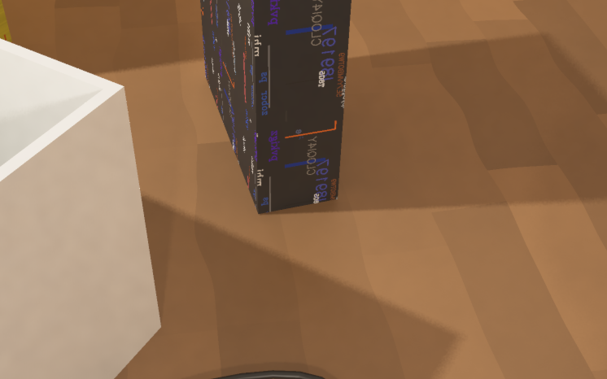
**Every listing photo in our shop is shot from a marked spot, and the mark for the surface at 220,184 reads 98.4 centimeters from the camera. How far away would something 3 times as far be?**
295.2 centimeters

